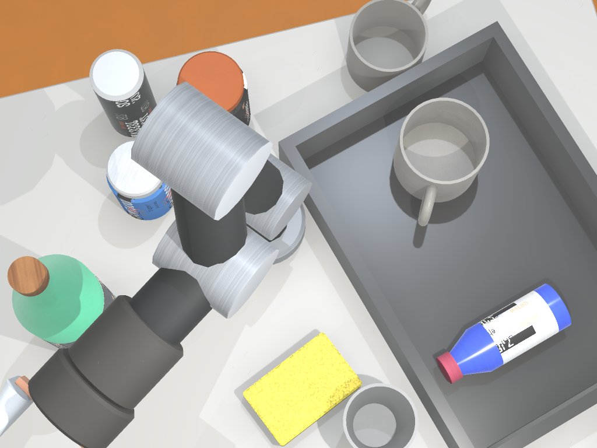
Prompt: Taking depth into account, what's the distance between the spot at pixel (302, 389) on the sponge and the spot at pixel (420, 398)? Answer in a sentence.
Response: The spot at pixel (302, 389) on the sponge and the spot at pixel (420, 398) are 4.8 inches apart.

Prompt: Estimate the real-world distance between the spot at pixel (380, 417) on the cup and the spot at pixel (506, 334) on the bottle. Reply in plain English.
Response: Straight-line distance, the spot at pixel (380, 417) on the cup to the spot at pixel (506, 334) on the bottle: 6.1 inches.

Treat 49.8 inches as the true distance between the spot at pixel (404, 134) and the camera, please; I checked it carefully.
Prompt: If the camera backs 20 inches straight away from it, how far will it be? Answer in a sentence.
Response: That comes to 69.8 inches.

